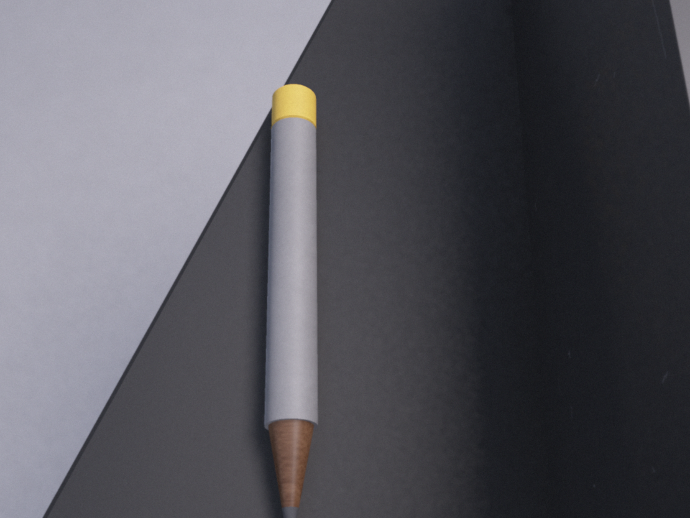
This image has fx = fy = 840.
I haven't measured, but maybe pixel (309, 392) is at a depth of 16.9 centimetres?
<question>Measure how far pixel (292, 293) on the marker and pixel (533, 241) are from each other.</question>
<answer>8.1 centimetres.</answer>
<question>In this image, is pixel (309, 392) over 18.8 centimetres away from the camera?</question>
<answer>Yes.</answer>
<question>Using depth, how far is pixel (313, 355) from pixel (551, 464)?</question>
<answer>7.4 centimetres.</answer>
